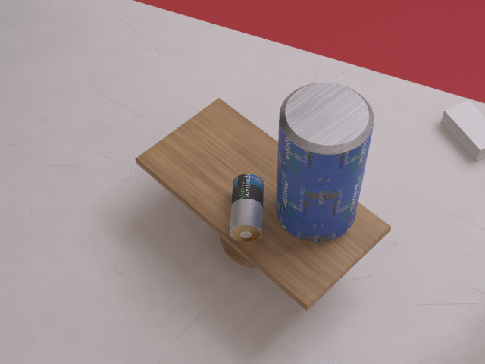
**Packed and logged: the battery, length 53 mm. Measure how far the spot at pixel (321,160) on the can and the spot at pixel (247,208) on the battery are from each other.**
97 mm

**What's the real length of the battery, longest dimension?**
53 mm

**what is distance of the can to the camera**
464 mm

